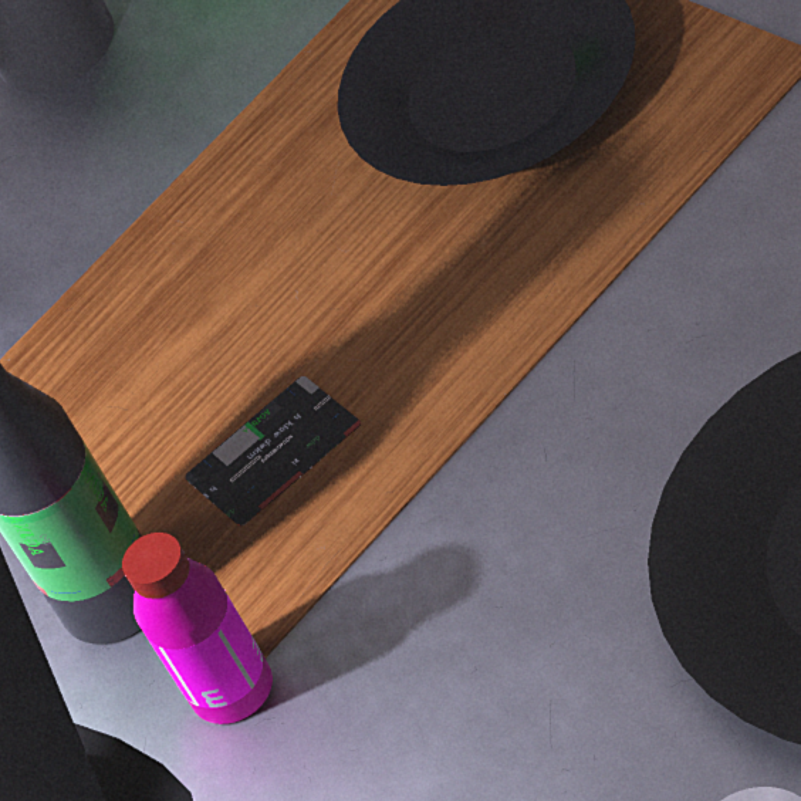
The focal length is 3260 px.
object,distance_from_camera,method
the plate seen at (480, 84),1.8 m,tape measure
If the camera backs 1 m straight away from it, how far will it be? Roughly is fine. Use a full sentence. It works out to 2.8 m.
